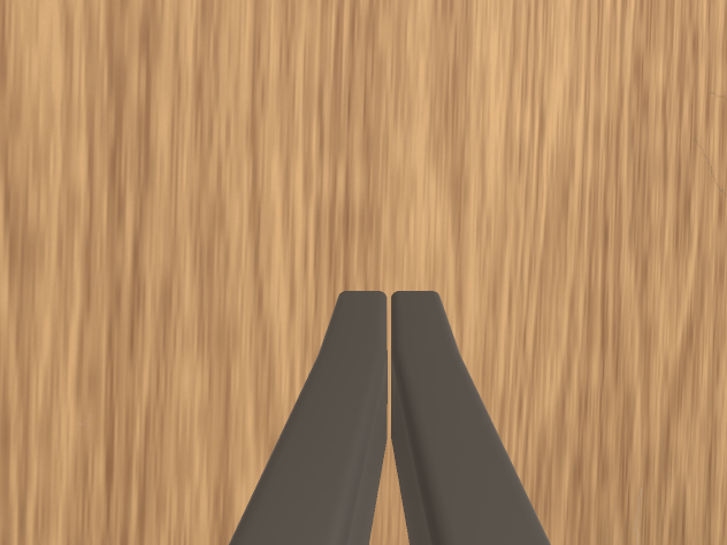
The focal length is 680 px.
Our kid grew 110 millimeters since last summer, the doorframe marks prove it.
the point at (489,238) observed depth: 221 millimeters.
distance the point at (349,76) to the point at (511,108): 56 millimeters.
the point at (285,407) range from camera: 200 millimeters.
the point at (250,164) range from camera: 195 millimeters.
